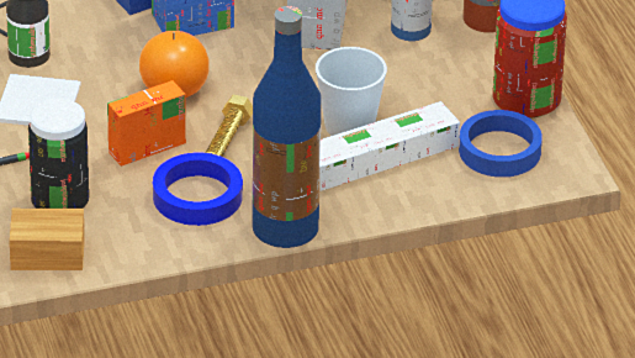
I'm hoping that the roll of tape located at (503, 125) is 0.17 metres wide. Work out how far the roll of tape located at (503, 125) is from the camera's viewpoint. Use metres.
4.4 metres
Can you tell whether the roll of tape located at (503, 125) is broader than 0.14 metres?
nope
